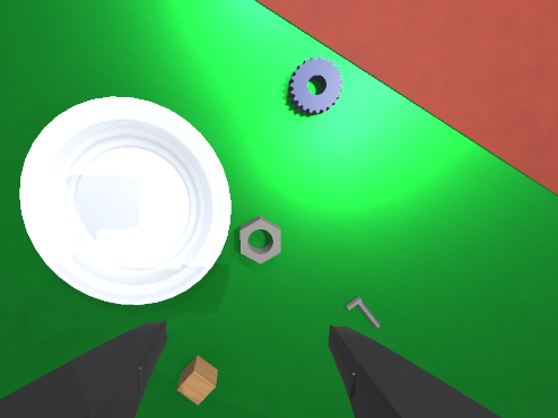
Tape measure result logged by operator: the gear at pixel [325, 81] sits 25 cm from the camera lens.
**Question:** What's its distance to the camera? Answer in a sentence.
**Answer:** The distance between the lens and the gear at pixel [325, 81] is 25 cm.

